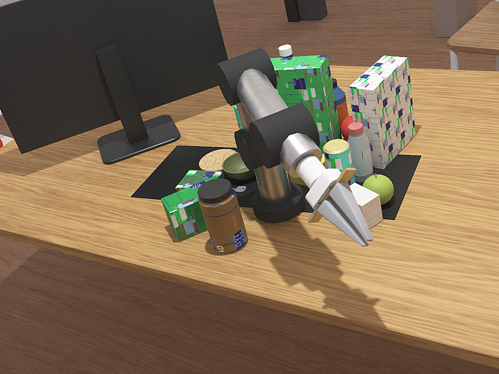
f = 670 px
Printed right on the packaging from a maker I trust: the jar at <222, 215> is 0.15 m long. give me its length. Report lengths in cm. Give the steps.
Actual size = 15.0 cm (your figure)
Answer: 15.0 cm
